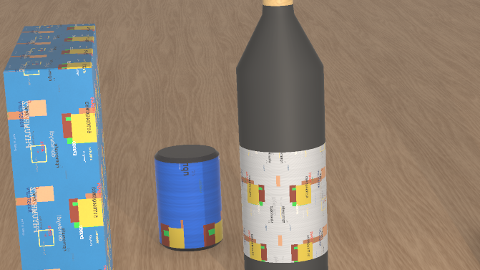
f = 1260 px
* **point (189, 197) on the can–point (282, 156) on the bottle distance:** 0.21 metres
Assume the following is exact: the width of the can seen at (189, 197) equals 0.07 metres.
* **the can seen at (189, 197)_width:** 0.07 metres
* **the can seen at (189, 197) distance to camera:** 1.38 metres
